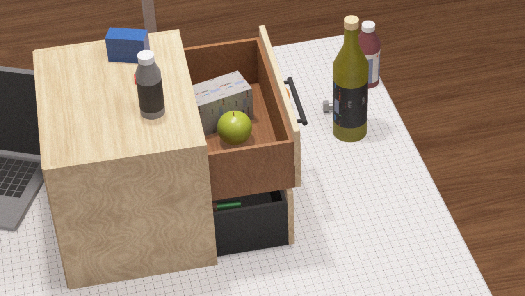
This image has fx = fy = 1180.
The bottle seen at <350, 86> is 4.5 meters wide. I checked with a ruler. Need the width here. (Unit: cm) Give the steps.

4.5 meters can't be right, so I'll go by the picture.
Depth ≈ 250.9 cm
Opposite edges: (333, 78), (368, 79)
Size in pixels = √((368 − 333)² + (79 − 78)²) = 35 px
True size = depth × size in pixels / focal length = 250.9 × 35 / 1180 = 7.4 cm
